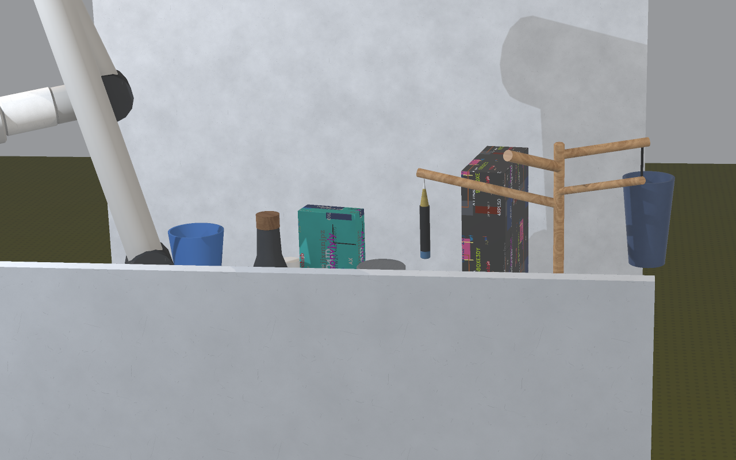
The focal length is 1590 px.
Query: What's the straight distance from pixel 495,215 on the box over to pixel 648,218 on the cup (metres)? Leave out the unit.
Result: 0.3
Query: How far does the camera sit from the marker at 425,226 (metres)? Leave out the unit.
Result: 2.1
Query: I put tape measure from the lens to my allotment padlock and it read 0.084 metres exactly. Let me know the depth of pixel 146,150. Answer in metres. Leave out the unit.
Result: 2.8
